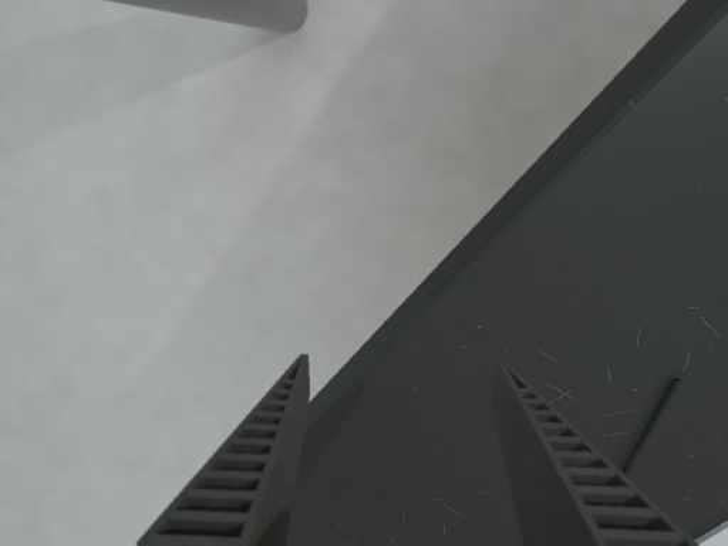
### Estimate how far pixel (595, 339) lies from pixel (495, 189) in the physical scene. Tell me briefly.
Estimated: 87.8 centimeters.

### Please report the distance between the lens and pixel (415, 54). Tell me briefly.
Around 88.6 centimeters.

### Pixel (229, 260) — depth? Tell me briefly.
Roughly 112.5 centimeters.

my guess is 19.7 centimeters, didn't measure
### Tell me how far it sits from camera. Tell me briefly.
I'd say 112.5 centimeters.

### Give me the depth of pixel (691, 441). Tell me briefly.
I'd say 20.7 centimeters.

